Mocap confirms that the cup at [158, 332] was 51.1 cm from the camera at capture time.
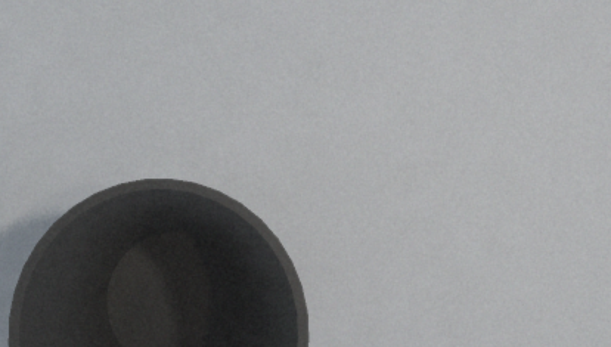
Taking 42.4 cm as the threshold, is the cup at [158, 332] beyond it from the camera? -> yes
